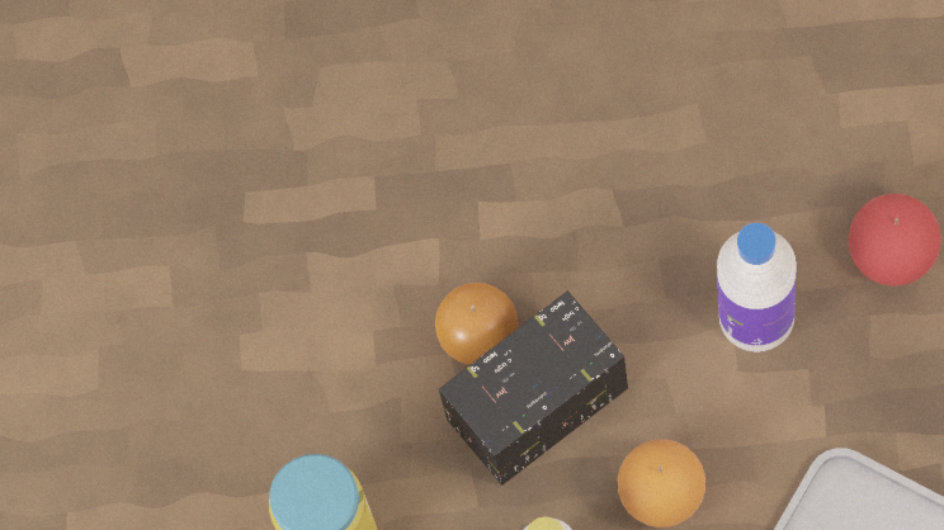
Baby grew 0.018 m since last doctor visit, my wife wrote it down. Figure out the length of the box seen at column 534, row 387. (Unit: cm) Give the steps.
Distance ≈ 269.5 cm
Edge pixels: (466, 440), (604, 333)
Apparent size = √((604 − 466)² + (440 − 333)²) = 175 px
Focal length ≈ 3400 px
Actual size = distance × apparent size / focal length = 269.5 × 175 / 3400 = 13.9 cm
